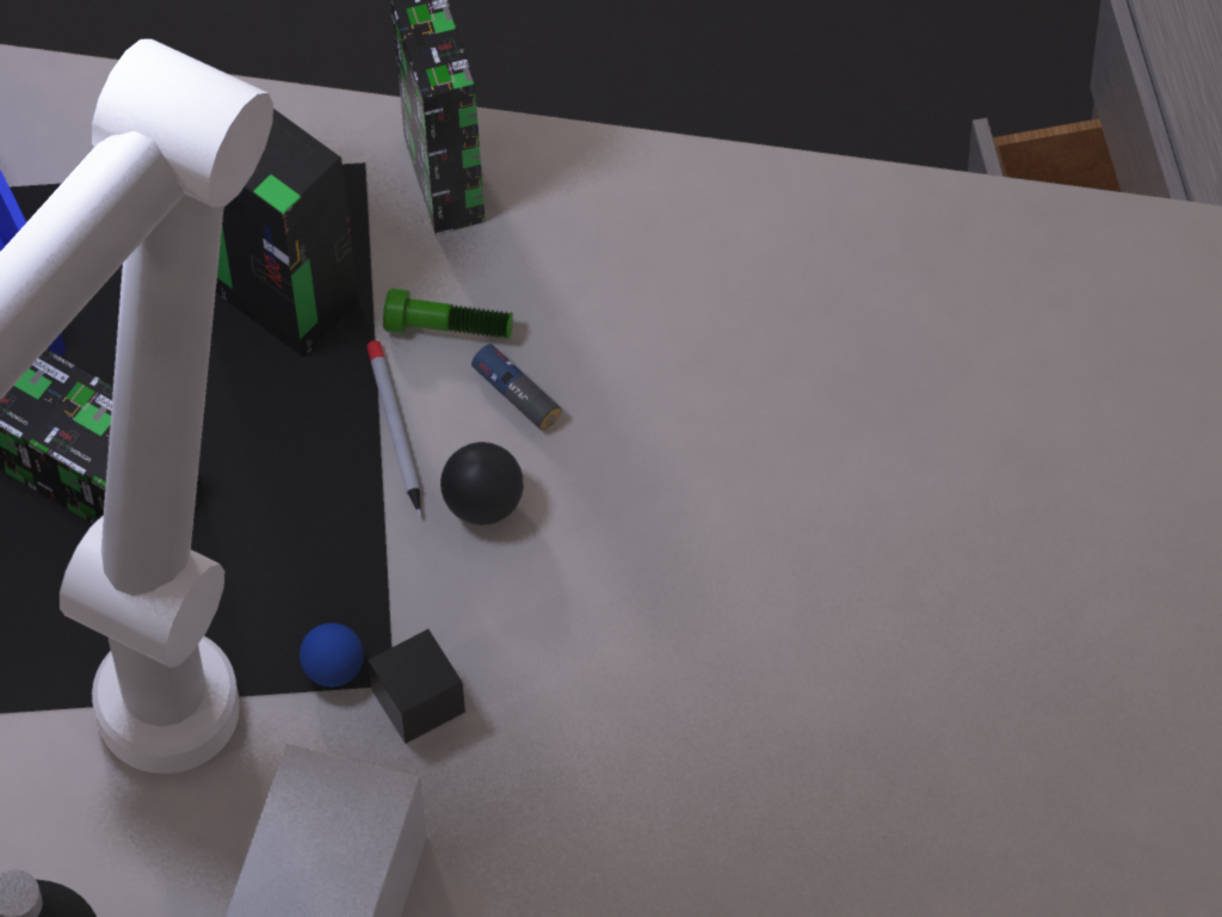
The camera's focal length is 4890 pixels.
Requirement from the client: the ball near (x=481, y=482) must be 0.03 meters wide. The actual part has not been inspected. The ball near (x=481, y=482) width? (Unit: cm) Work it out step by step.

Depth ≈ 330.8 cm
Edge pixels: (440, 483), (523, 483)
Apparent size = 523 - 440 = 83 px
Physical size = depth · apparent size / focal length = 330.8 · 83 / 4890 = 5.6 cm
